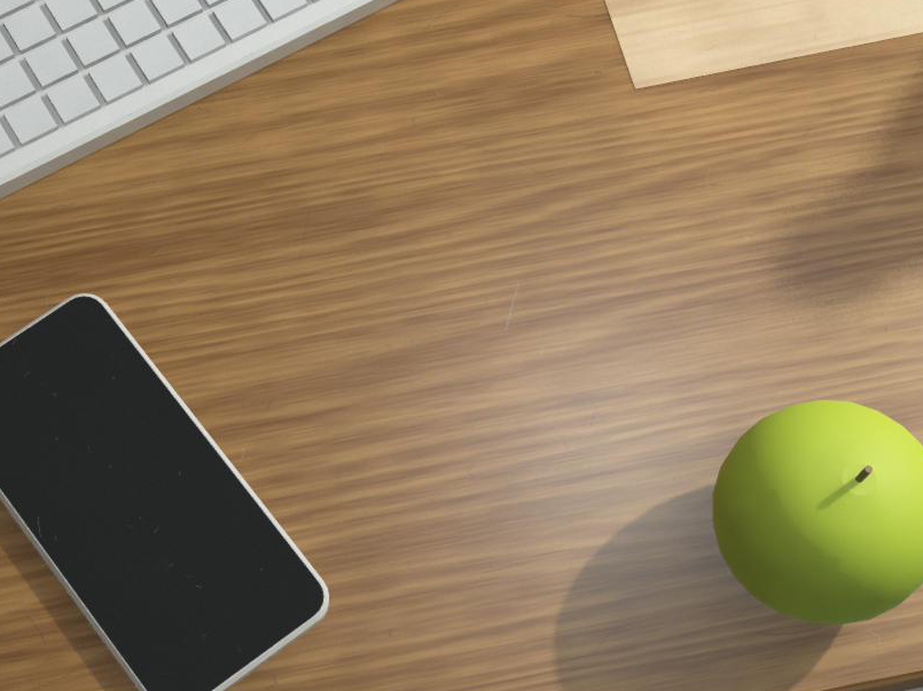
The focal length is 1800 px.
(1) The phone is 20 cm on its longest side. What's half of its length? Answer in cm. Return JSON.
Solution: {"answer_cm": 10}
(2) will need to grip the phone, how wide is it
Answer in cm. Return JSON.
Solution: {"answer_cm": 9.6}
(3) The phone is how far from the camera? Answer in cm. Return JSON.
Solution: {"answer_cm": 83.6}
